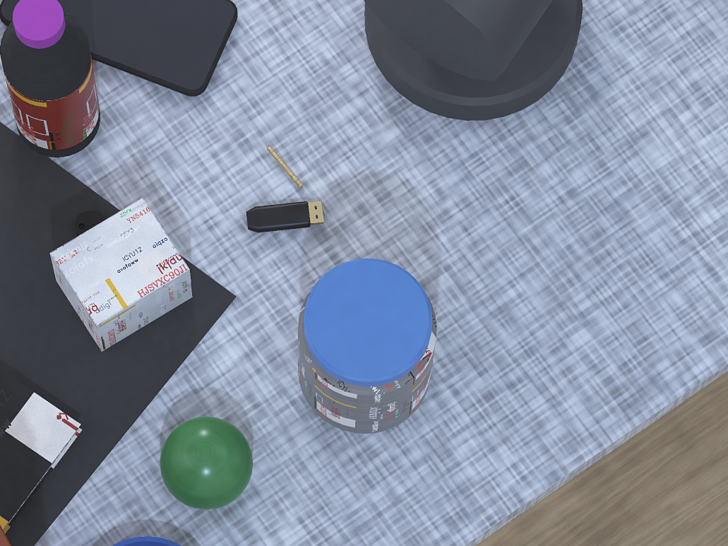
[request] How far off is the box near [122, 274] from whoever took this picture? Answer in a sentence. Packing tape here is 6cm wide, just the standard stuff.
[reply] It's 203cm away.
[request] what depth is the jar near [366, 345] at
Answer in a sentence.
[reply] It's 196cm away.
